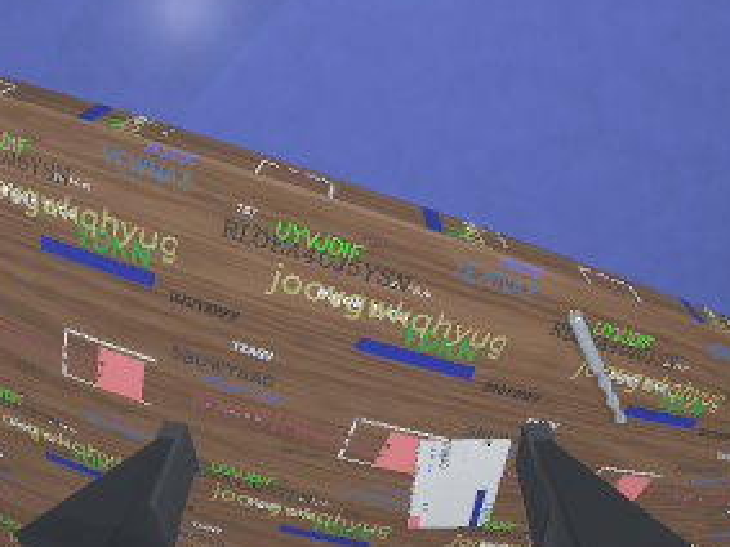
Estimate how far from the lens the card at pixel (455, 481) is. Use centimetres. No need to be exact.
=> roughly 32 centimeters
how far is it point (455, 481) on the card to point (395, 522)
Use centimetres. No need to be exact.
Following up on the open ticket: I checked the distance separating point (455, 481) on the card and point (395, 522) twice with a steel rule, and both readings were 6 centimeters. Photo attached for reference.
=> 6 centimeters
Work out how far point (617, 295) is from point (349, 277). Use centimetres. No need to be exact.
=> roughly 15 centimeters
